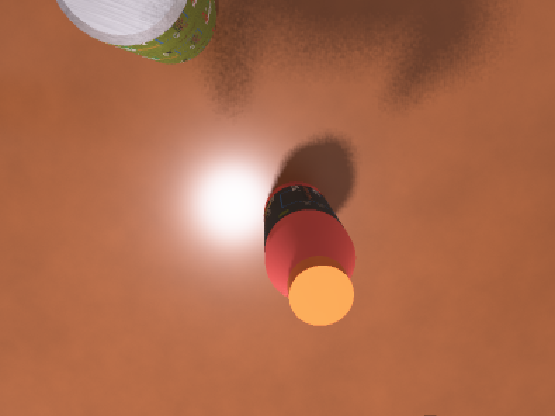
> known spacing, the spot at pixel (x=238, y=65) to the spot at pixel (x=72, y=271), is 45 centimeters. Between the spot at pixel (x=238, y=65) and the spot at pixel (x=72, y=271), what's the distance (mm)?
450 mm
